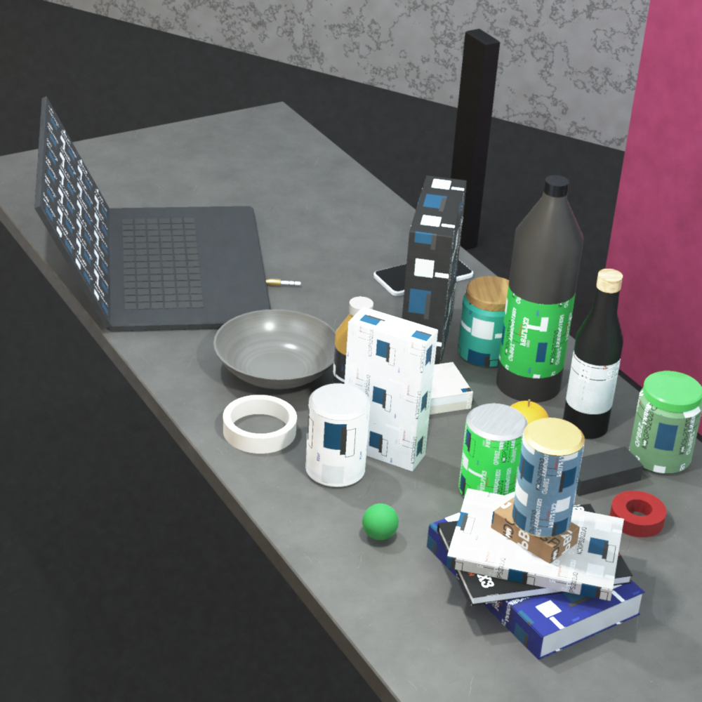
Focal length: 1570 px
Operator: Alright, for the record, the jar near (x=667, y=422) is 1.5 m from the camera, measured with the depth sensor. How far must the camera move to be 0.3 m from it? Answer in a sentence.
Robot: Going by the figure you gave, it's 1.2 m.
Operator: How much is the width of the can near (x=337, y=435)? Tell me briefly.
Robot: 0.06 m wide.
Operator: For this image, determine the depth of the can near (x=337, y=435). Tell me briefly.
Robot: 1.46 m from the camera.
